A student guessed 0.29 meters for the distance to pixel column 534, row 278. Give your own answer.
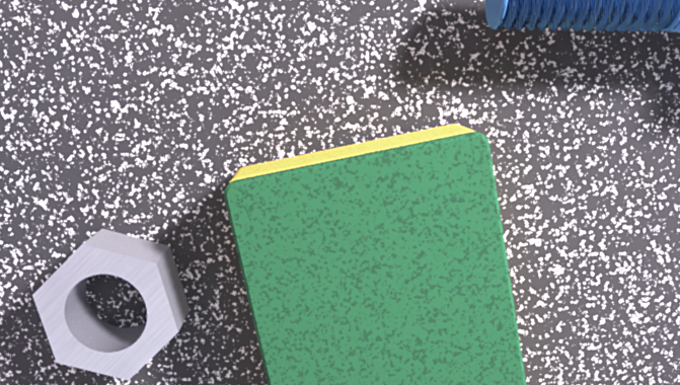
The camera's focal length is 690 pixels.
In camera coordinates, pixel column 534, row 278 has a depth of 0.228 meters.
